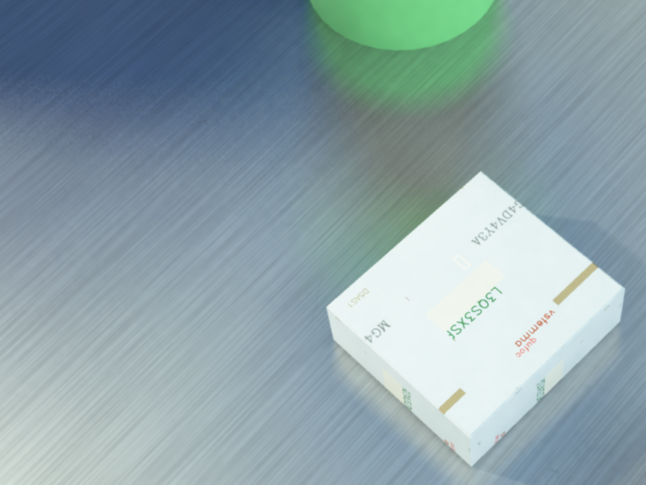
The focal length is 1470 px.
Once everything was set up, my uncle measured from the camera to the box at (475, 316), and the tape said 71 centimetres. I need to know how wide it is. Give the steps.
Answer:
Depth = 71.0 cm, as given
Edges: (392, 393), (555, 233)
Size in the image = √((555 − 392)² + (393 − 233)²) = 228 px
True size = depth × size in the image ÷ focal length = 71.0 × 228 ÷ 1470 = 11.0 cm
